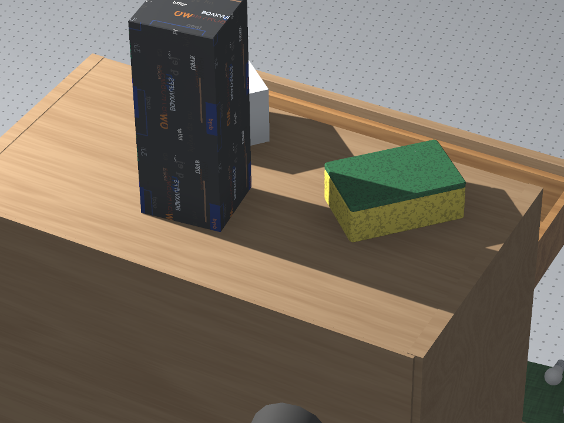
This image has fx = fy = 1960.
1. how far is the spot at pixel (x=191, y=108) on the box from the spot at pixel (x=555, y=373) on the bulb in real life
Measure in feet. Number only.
2.4
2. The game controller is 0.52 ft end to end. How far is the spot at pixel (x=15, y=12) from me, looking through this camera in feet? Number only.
13.4
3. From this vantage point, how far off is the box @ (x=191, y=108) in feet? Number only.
5.4
